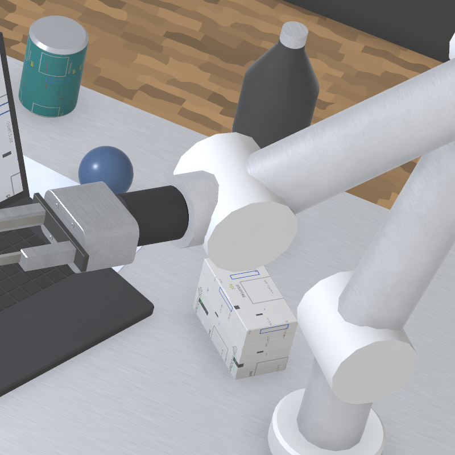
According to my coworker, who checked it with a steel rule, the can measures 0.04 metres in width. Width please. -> The answer is 0.04 metres.
